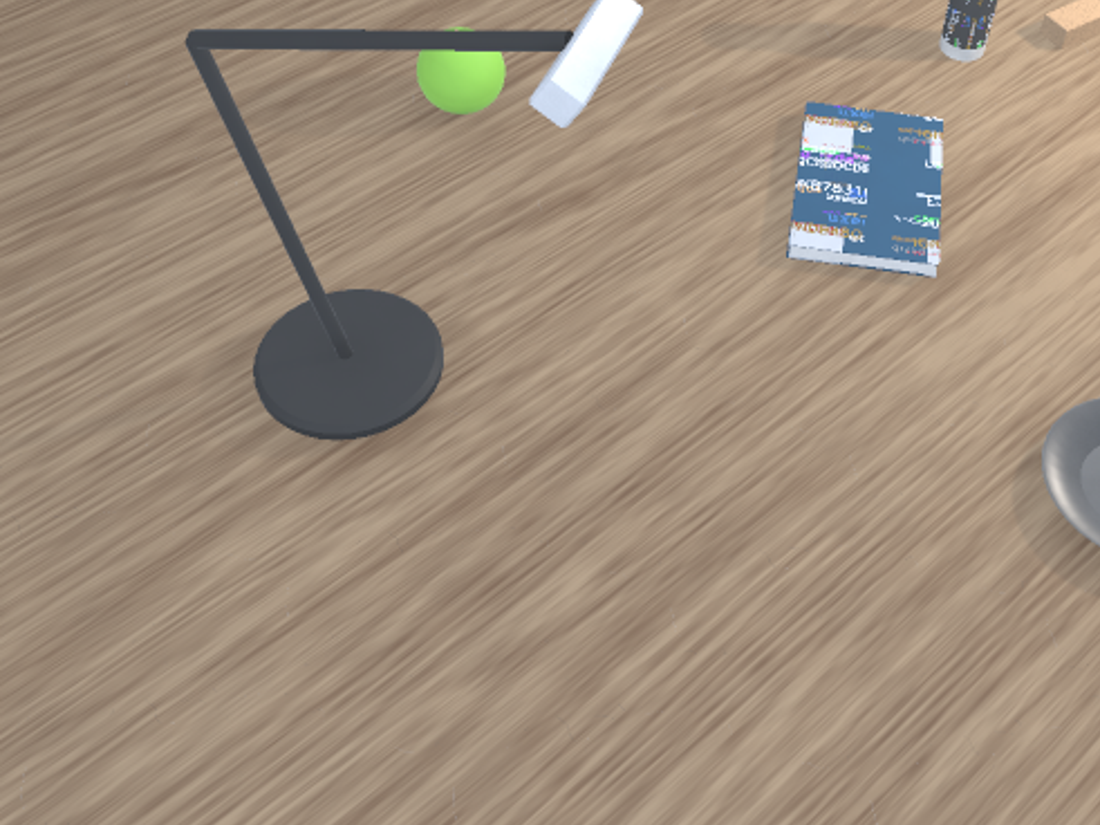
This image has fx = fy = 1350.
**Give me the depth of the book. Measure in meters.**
1.21

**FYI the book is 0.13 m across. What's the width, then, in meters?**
0.13

